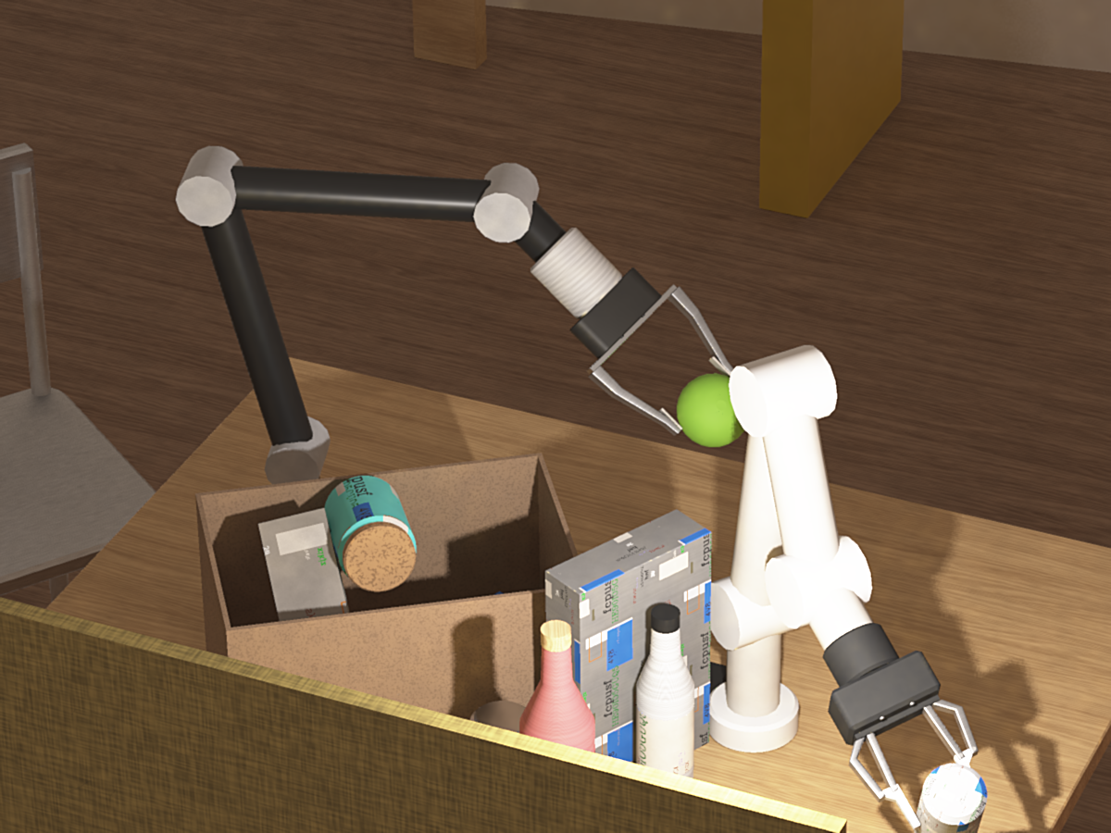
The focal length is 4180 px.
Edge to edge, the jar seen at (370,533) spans 0.08 m.
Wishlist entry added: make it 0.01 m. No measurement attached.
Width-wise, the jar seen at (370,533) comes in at 0.08 m.
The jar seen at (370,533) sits 4.4 m from the camera.
